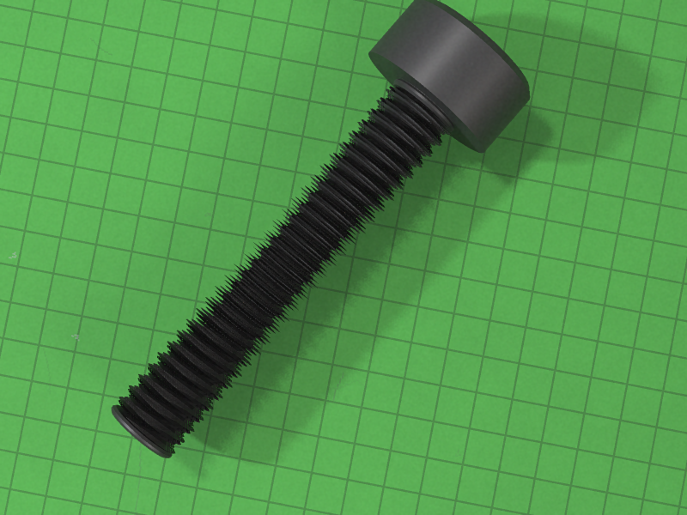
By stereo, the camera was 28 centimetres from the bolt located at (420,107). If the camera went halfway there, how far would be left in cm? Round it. 14 centimetres
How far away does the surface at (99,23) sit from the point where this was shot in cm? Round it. 30 centimetres
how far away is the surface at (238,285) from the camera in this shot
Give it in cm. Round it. 28 centimetres
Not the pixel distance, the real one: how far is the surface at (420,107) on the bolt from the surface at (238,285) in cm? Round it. 5 centimetres
